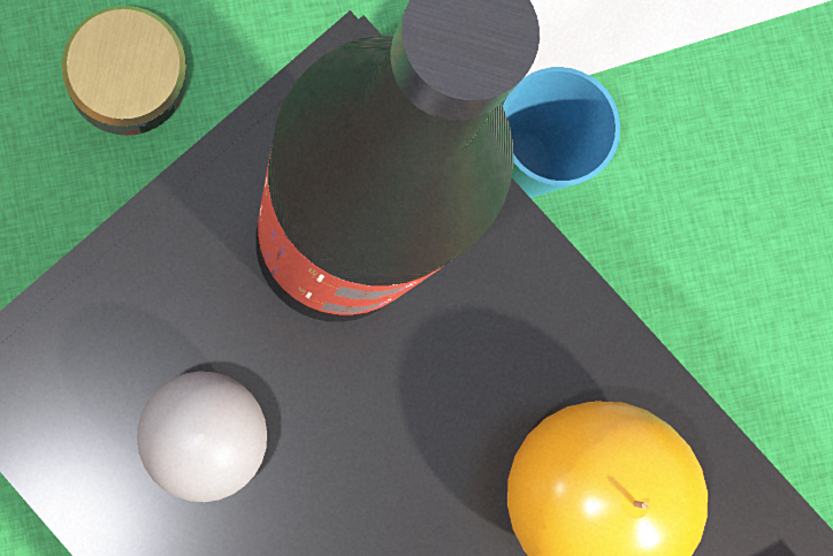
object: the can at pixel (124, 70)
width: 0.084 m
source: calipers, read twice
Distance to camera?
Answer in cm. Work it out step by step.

Real span ≈ 8.4 cm (as stated)
Edge pixels: (62, 70), (185, 70)
Span in the image = 185 - 62 = 123 px
Focal length ≈ 1170 px
Depth = focal length × real span / span in the image = 1170 × 8.4 / 123 = 79.9 cm
